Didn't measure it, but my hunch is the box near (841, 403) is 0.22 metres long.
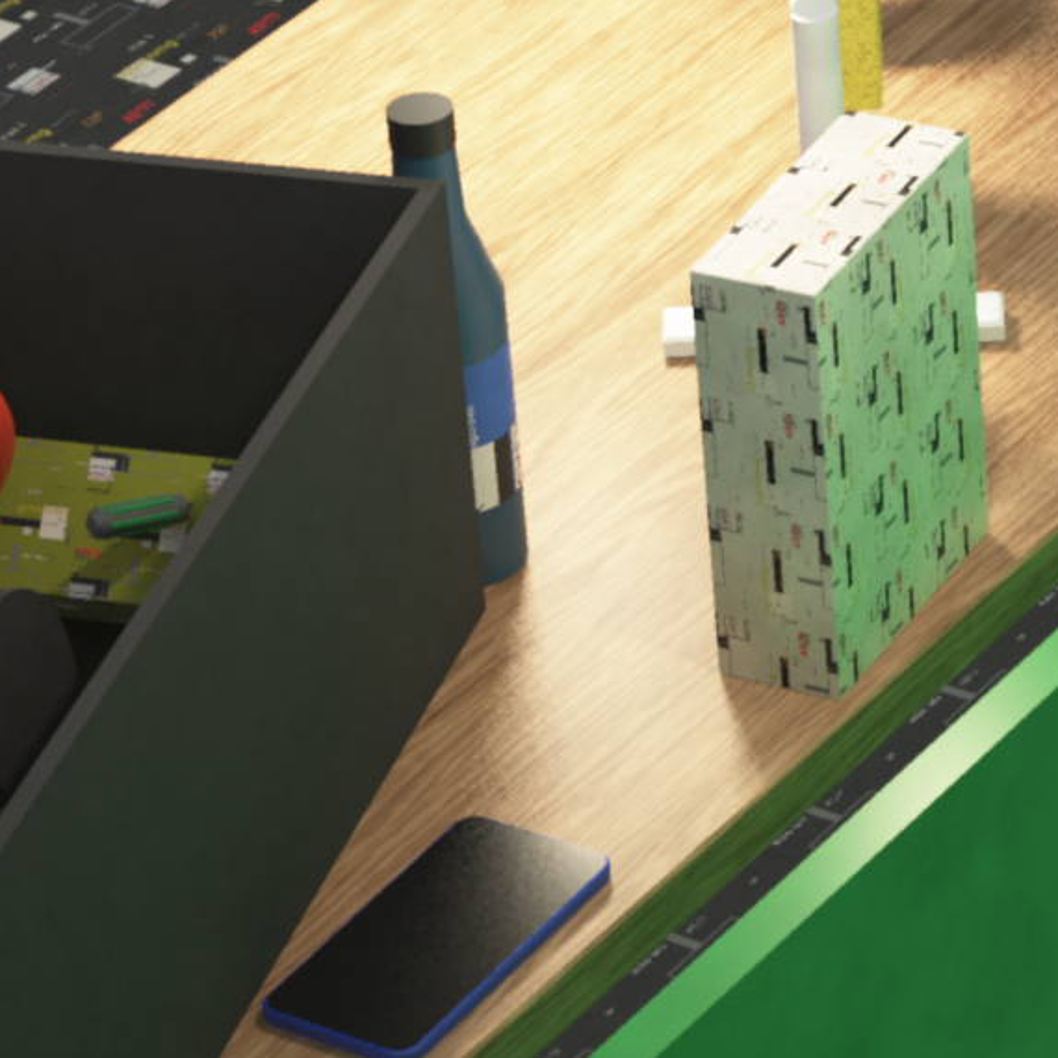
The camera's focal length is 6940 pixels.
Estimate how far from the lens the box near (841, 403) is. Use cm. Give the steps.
Physical span ~ 24.1 cm
Opposite edges: (825, 131), (853, 686)
Span in pixels = sqrt((853 - 825)**2 + (686 - 131)**2) = 556 px
Depth = focal length * physical span / span in pixels = 6940 * 24.1 / 556 = 300.8 cm
